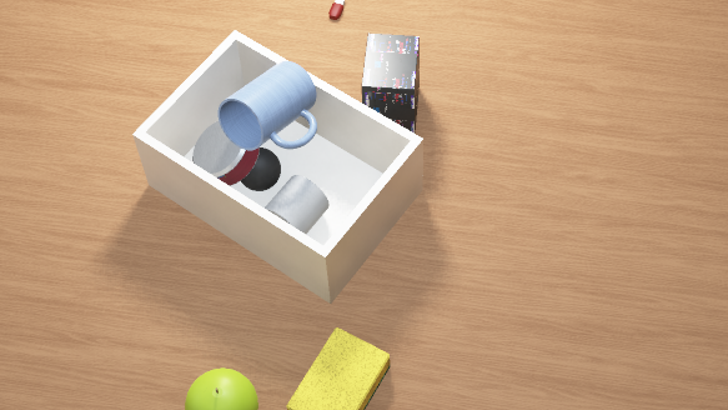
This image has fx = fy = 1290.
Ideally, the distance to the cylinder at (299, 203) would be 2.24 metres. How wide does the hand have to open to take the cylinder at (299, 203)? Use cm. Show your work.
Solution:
Depth ~ 160.9 cm
Edges: (281, 189), (317, 220)
Size in pixels = sqrt((317 - 281)**2 + (220 - 189)**2) = 48 px
Actual size = depth * size in pixels / focal length = 160.9 * 48 / 1290 = 6.0 cm
